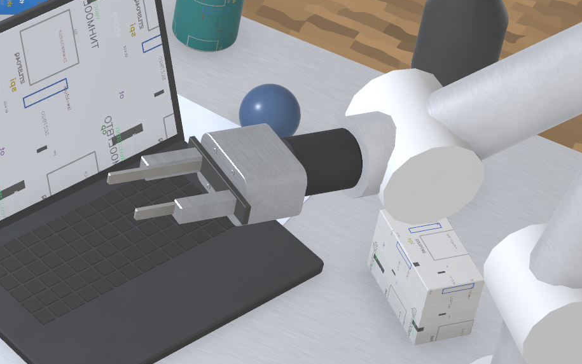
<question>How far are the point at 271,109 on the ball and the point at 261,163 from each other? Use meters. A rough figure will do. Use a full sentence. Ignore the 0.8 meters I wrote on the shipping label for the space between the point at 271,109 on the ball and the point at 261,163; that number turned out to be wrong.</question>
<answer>Taking depth into account, the point at 271,109 on the ball and the point at 261,163 are 0.6 meters apart.</answer>
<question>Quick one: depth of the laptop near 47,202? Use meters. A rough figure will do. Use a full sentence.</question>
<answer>In camera coordinates, the laptop near 47,202 has a depth of 3.2 meters.</answer>
